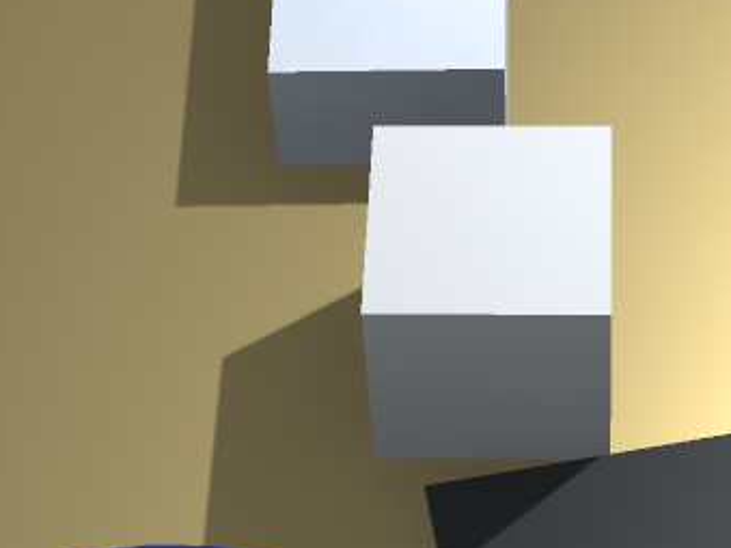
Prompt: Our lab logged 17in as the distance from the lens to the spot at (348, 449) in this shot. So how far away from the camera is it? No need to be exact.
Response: 17in

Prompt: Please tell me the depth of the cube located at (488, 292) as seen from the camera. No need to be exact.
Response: 16in

